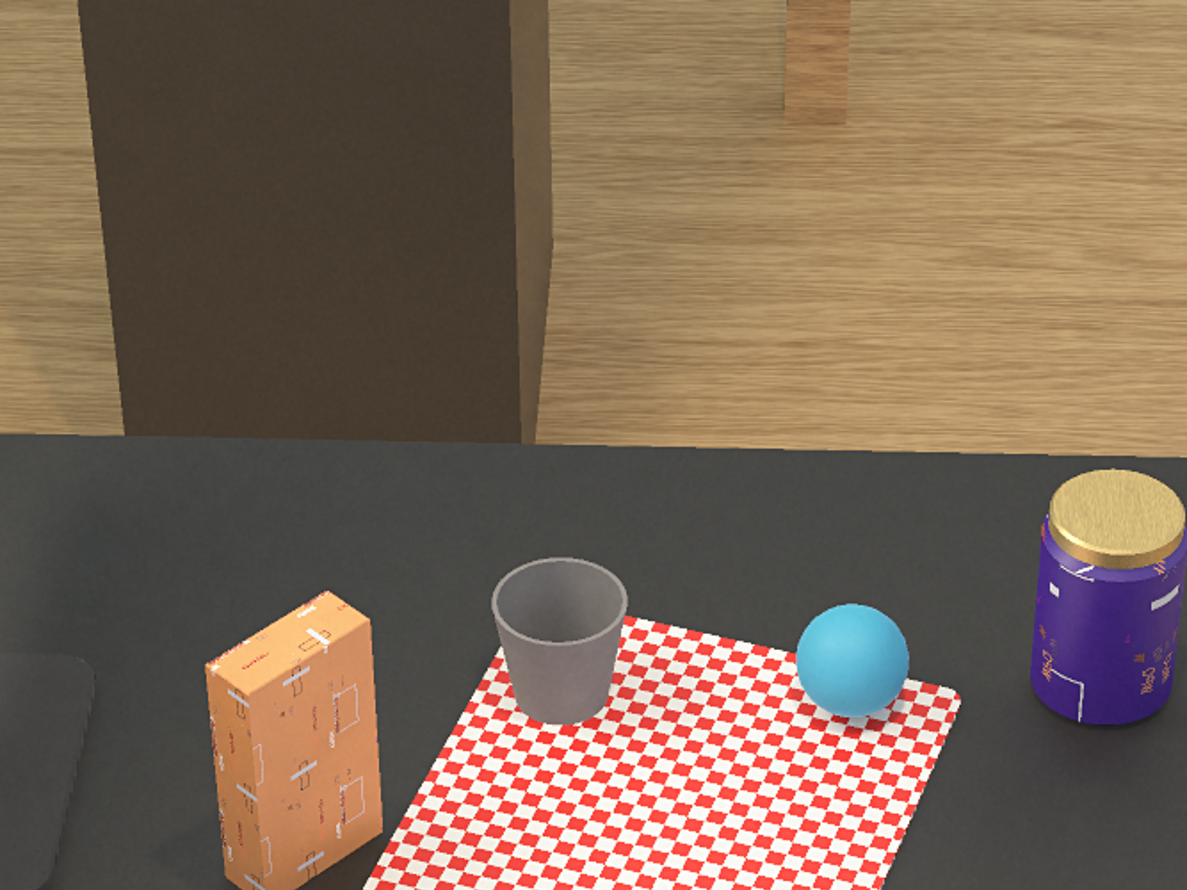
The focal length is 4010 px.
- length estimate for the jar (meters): 0.16
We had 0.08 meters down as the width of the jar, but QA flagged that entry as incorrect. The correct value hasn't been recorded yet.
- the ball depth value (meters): 2.44
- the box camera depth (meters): 2.32
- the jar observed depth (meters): 2.4
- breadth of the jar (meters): 0.09
